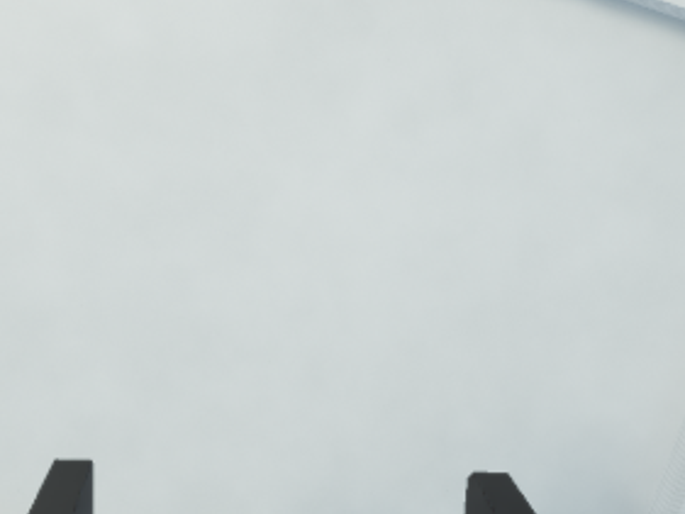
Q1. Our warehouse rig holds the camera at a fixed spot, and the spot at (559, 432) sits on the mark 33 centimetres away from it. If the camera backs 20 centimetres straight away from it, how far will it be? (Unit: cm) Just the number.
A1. 53

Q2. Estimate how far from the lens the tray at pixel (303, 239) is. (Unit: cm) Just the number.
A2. 30

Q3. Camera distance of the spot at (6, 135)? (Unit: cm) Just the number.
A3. 27

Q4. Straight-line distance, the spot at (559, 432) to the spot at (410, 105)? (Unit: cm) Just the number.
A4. 14

